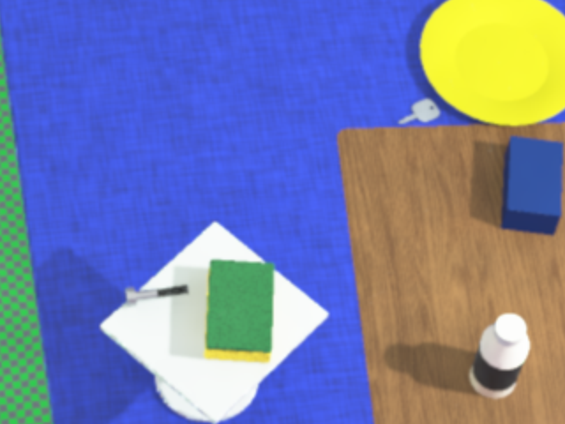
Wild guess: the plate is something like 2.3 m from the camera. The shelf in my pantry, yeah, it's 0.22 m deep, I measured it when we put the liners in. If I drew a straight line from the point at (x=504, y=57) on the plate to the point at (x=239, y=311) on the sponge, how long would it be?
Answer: 0.5 m
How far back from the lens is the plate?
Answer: 2.7 m
